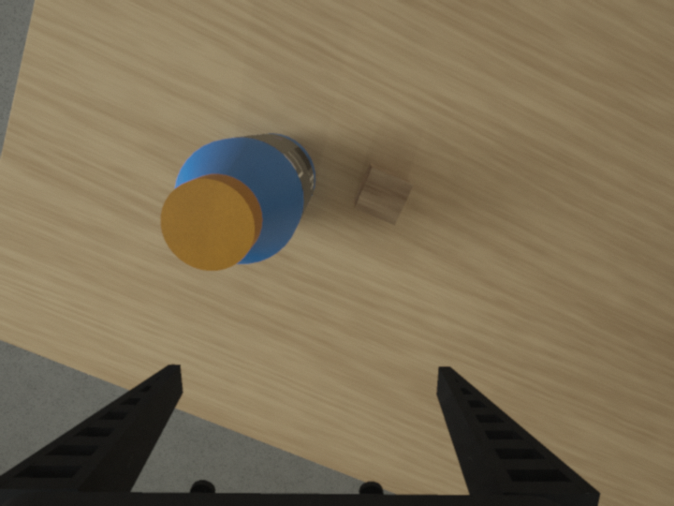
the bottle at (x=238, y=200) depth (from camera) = 13.2 centimeters
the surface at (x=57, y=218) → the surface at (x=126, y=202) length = 4.6 centimeters
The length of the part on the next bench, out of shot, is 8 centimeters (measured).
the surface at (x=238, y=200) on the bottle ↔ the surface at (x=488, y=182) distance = 17.3 centimeters
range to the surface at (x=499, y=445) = 10.8 centimeters
